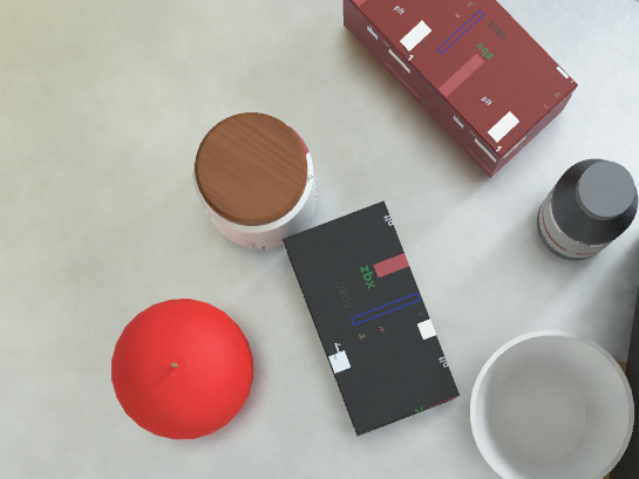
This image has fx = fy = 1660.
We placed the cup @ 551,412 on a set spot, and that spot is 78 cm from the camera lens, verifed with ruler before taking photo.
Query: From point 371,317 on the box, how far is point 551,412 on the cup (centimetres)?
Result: 11.1
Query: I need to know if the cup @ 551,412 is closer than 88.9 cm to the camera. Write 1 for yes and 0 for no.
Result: 1
